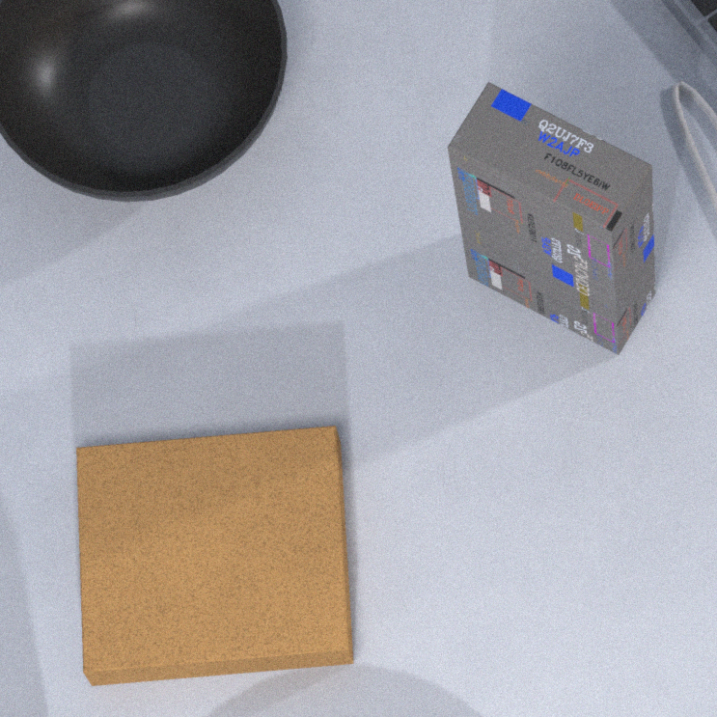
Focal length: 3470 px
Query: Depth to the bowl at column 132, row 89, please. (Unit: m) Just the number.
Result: 1.89
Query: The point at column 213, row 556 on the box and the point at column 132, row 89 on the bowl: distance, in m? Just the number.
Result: 0.28
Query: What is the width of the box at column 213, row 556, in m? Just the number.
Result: 0.14
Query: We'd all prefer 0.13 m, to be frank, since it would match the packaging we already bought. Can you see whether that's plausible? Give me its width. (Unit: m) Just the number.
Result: 0.14
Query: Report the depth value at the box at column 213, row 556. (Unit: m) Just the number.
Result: 1.77
